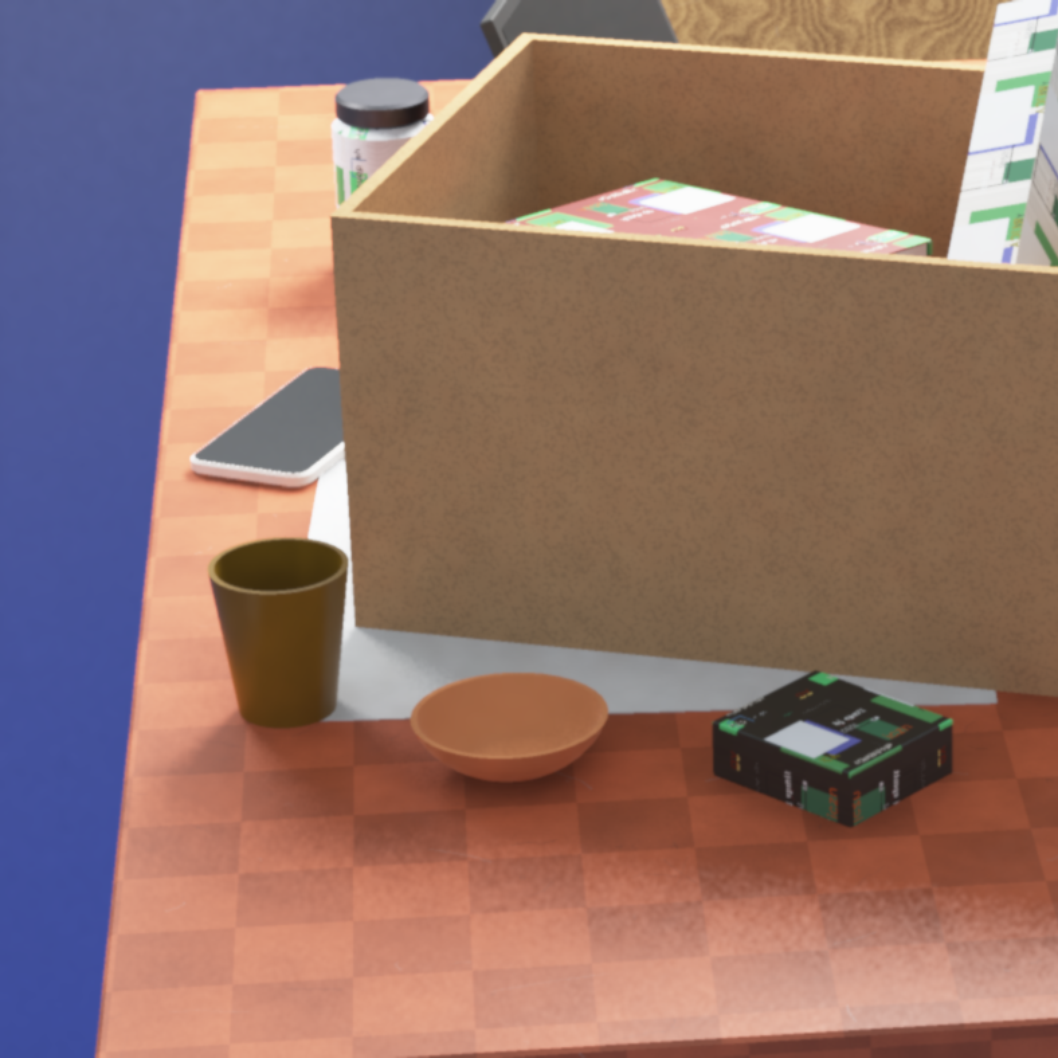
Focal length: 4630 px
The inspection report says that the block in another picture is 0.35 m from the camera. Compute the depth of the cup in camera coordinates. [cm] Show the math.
Real size: about 5.7 cm
Endpoints: (222, 633), (343, 633)
Size in pixels = 343 - 222 = 121 px
Distance from the camera = focal length * real size / size in pixels = 4630 * 5.7 / 121 = 218.1 cm
